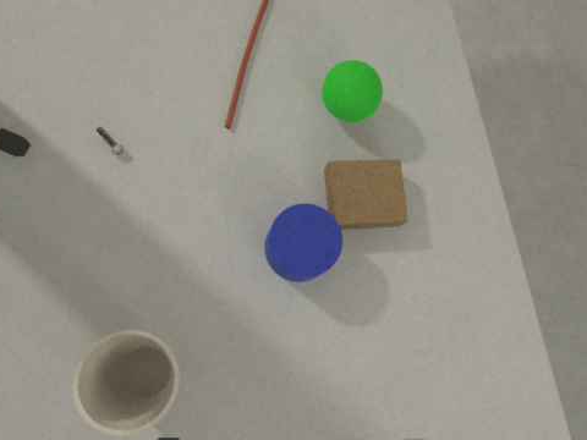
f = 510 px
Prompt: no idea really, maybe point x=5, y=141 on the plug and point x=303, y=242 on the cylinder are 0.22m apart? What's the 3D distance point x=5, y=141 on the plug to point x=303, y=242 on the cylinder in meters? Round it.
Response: Estimated: 0.27m.

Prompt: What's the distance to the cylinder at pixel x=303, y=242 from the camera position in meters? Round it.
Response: It's 0.42m away.

